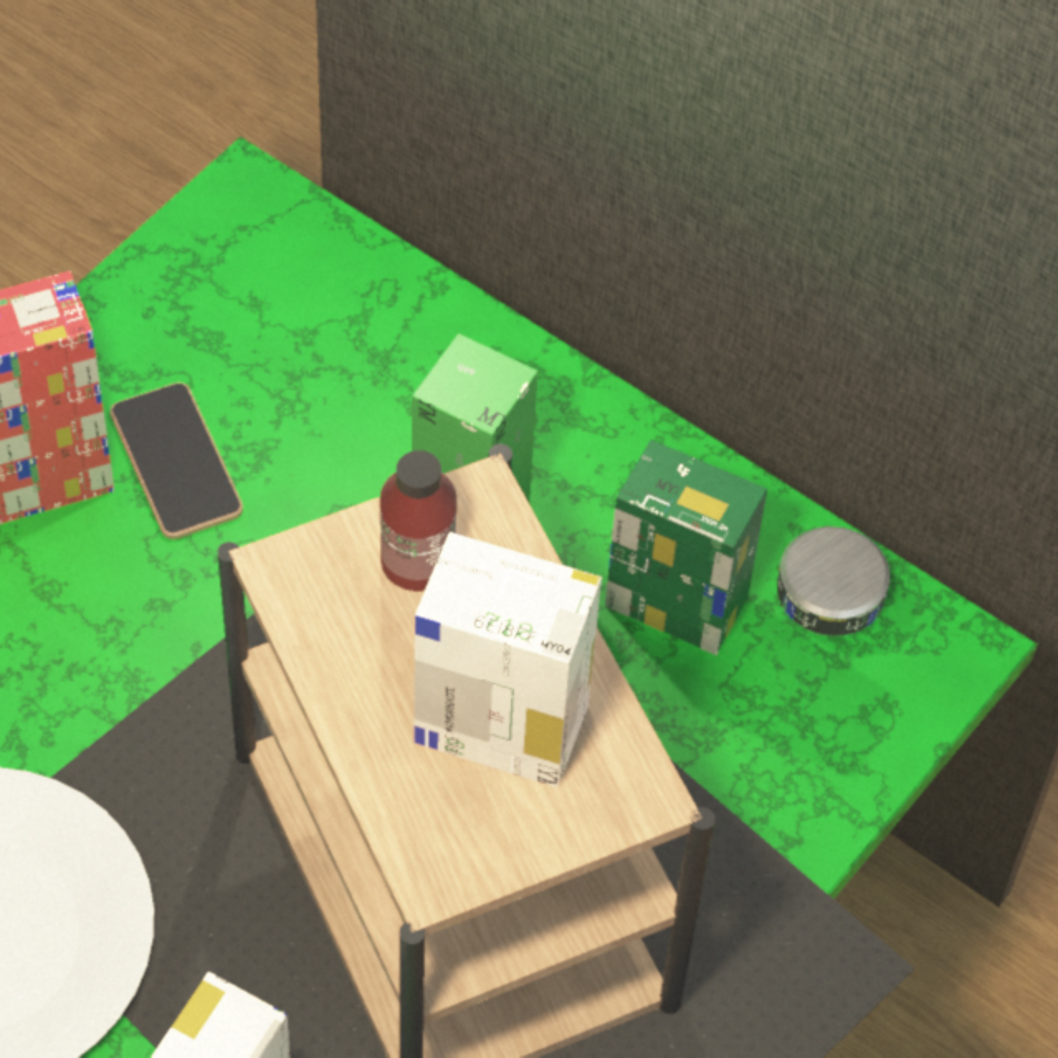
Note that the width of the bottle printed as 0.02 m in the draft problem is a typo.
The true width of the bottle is 0.05 m.
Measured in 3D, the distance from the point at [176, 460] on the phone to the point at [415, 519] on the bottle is 0.51 m.
